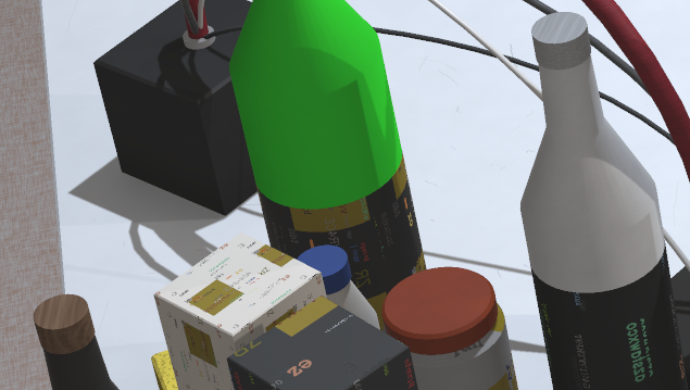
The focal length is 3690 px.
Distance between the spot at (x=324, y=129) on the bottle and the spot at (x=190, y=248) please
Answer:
1 ft.
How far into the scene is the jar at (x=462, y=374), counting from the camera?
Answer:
7 ft.
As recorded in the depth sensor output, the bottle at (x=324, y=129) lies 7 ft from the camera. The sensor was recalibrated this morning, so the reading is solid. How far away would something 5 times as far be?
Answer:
35 ft.
